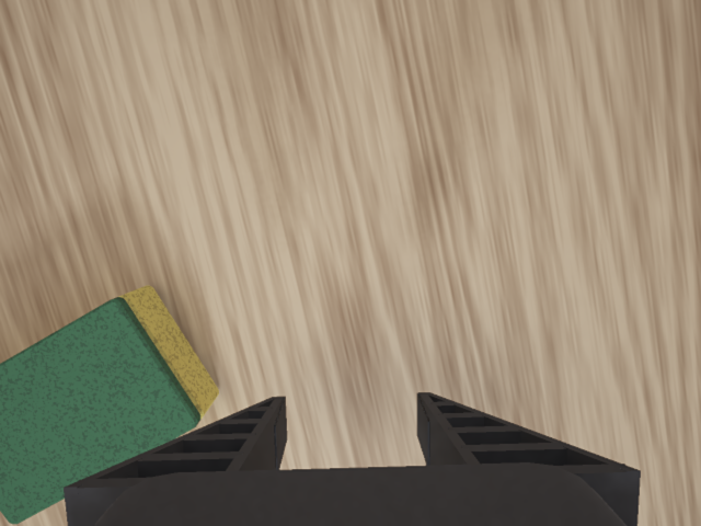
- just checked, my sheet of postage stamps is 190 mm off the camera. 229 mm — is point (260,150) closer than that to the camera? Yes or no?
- Yes
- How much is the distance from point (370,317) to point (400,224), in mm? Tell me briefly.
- 47 mm or so.
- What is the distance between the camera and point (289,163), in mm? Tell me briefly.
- Point (289,163) sits about 189 mm away.
